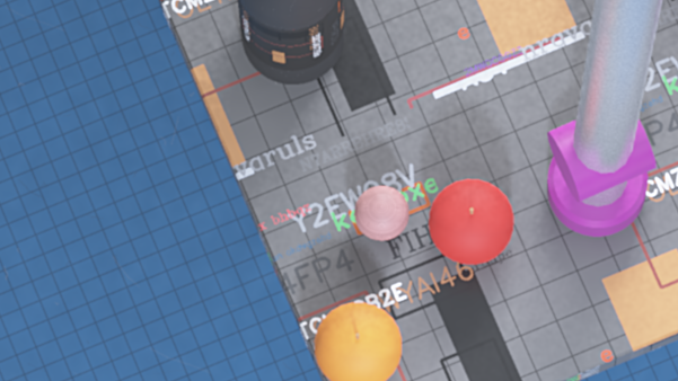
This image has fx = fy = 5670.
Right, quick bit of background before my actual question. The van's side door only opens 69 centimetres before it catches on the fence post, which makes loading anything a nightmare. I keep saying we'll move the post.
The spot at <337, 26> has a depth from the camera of 408 centimetres.
